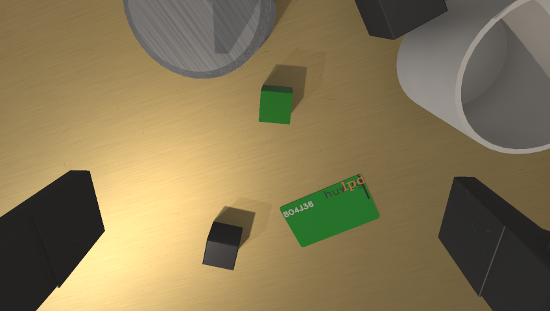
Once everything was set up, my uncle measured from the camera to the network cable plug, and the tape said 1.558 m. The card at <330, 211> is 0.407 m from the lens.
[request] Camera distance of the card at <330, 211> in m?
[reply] 0.407
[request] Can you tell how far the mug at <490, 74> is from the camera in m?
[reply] 0.333
